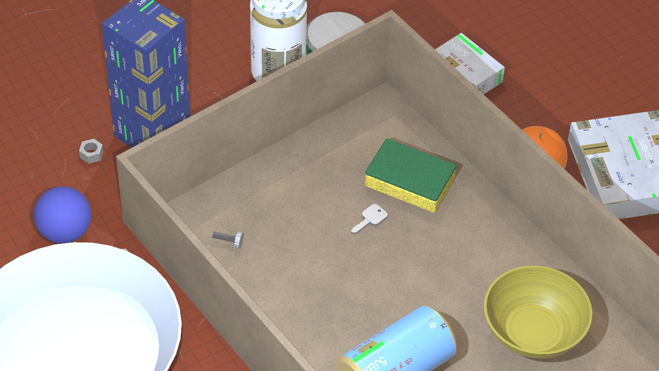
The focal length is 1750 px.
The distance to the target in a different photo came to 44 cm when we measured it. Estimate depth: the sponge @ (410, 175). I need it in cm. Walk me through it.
Physical size ≈ 6.6 cm
Endpoints: (400, 199), (419, 150)
Size in the image = sqrt((419 - 400)^2 + (199 - 150)^2) = 53 px
Distance = focal length * physical size / size in the image = 1750 * 6.6 / 53 = 217.9 cm
